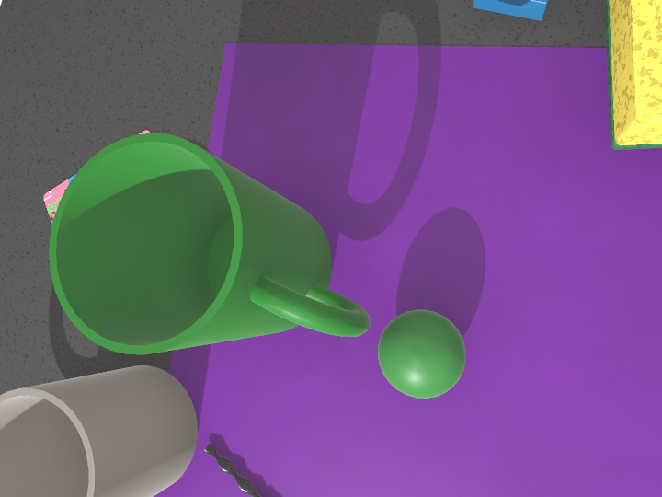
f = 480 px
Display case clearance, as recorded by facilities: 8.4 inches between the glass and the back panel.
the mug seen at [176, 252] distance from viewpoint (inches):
9.6
